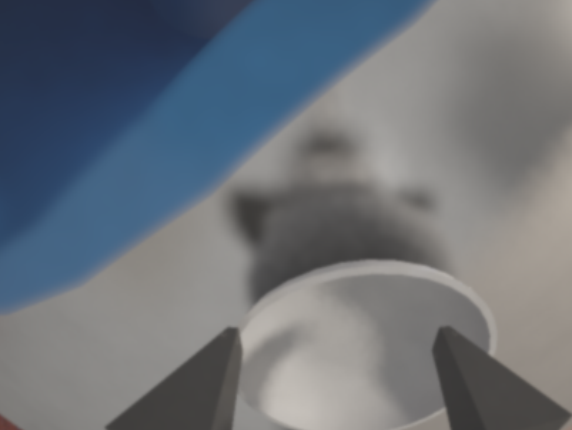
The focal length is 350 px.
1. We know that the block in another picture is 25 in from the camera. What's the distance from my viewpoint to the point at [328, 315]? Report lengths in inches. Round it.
That's 6 in.
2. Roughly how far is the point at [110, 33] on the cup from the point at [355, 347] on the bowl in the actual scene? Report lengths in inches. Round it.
Estimated: 6 in.
